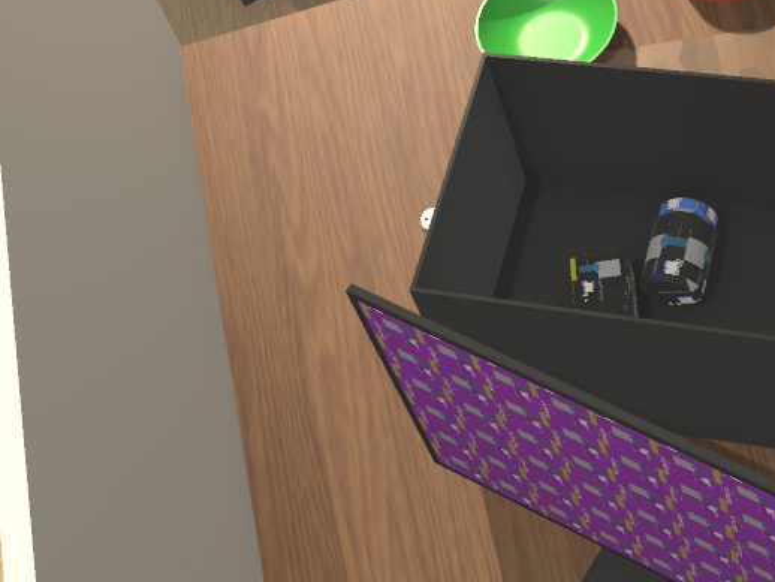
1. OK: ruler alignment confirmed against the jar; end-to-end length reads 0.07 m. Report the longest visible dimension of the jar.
0.07 m
